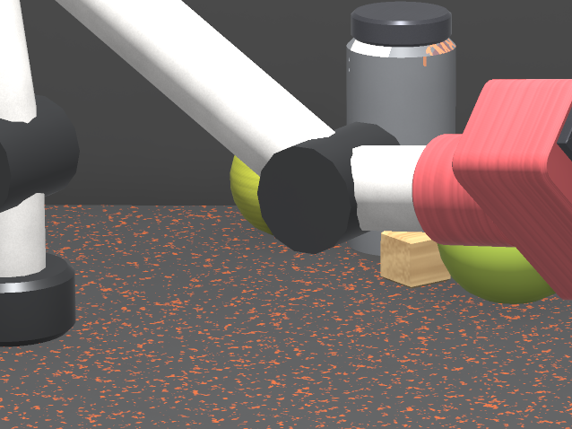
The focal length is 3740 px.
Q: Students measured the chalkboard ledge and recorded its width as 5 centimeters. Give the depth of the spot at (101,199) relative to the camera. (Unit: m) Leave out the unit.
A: 2.26
